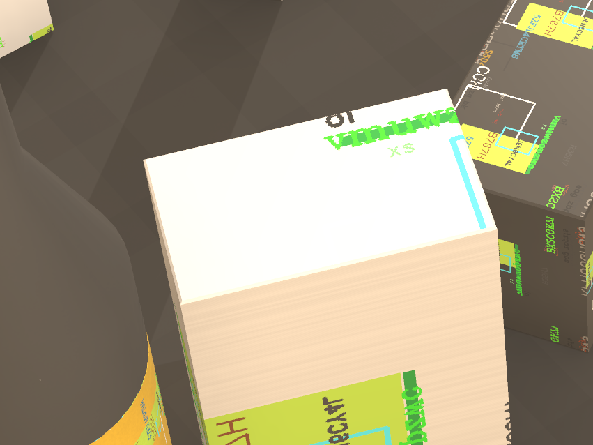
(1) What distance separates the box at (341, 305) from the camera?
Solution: 86.8 cm
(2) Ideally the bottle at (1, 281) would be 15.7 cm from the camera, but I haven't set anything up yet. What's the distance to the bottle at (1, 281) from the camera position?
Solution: 78.6 cm
